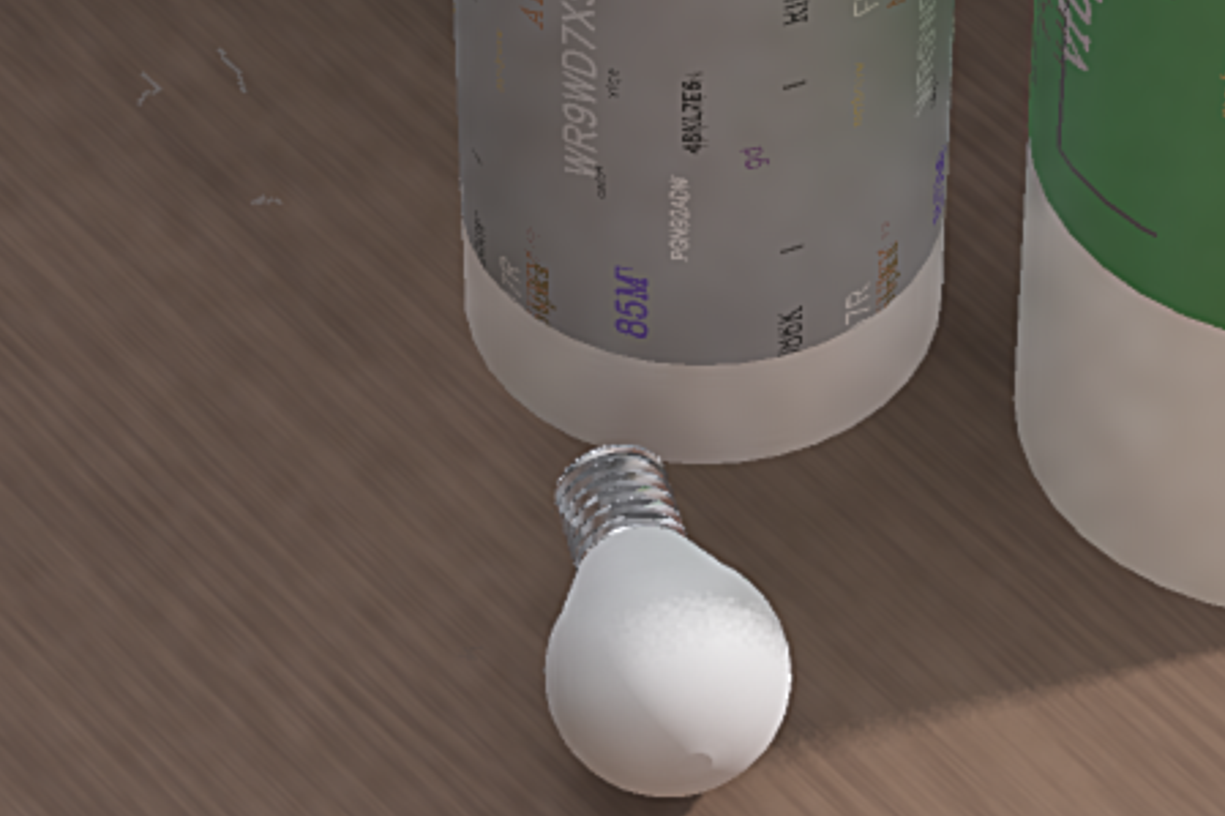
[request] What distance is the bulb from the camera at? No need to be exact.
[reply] 0.66 m
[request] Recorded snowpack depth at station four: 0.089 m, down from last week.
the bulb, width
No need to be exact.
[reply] 0.02 m
